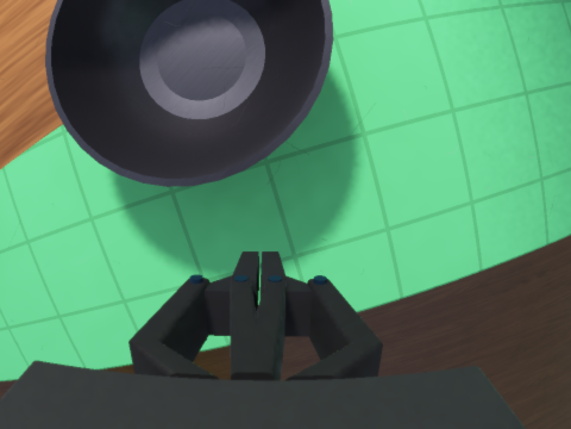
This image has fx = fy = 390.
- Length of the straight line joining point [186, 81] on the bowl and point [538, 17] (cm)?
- 20.3 cm
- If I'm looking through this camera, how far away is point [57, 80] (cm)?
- 13.3 cm
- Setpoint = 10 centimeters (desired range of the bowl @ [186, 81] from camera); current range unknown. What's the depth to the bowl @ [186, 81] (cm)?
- 17.6 cm
